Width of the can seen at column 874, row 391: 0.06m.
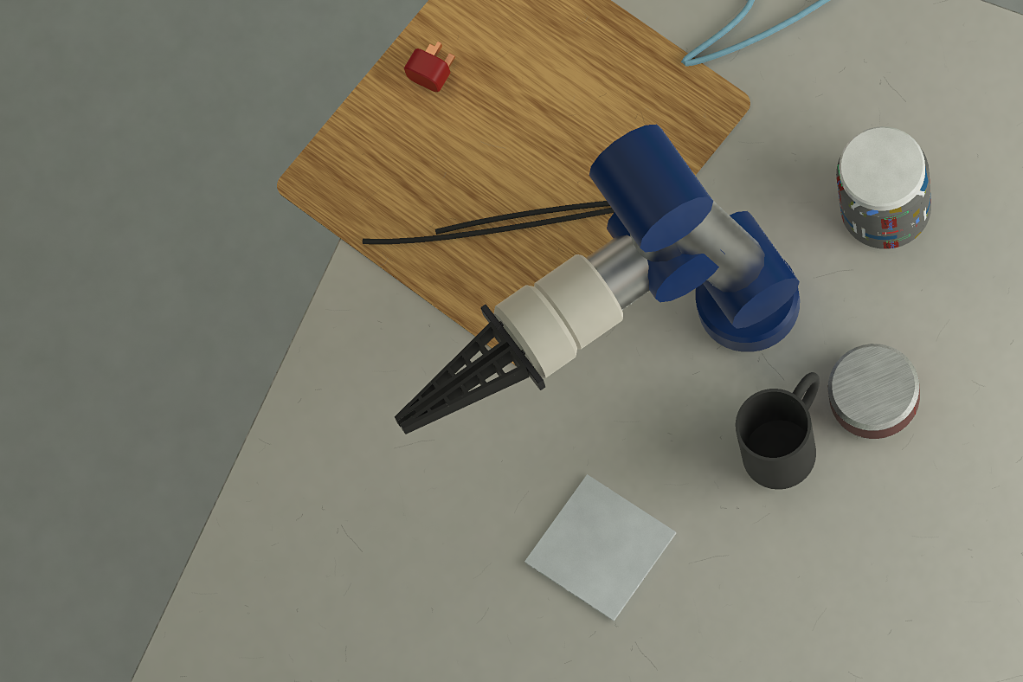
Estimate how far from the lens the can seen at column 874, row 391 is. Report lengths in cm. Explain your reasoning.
Actual size ≈ 6.0 cm (given)
Edge pixels: (828, 391), (919, 391)
Apparent size = 919 − 828 = 91 px
Focal length ≈ 4040 px
Distance = focal length × actual size ÷ apparent size = 4040 × 6.0 ÷ 91 = 266.4 cm
